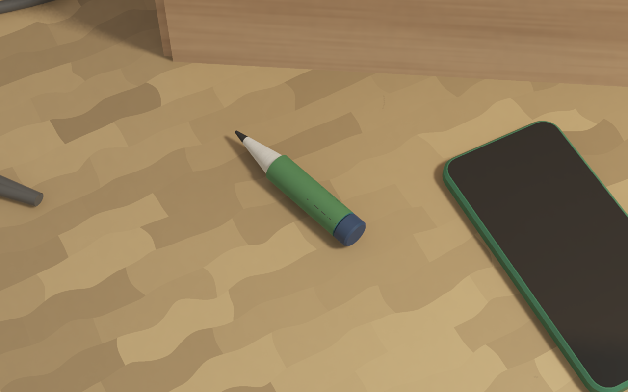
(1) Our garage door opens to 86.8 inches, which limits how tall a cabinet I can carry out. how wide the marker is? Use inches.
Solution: About 0.6 inches.
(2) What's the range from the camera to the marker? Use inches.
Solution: About 21.2 inches.
